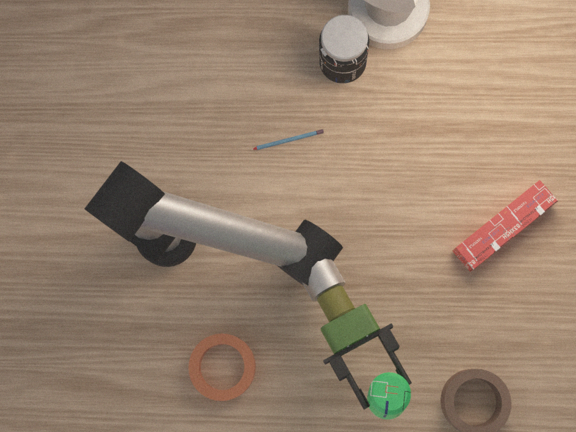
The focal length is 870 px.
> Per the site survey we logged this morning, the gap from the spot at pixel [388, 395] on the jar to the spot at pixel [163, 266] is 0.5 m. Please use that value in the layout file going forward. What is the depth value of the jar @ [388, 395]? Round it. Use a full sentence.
Relative to the camera, the jar @ [388, 395] sits at a depth of 1.4 m.
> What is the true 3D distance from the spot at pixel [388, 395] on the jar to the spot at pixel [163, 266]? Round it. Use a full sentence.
The vector from the spot at pixel [388, 395] on the jar to the spot at pixel [163, 266] has a length of 0.5 m.
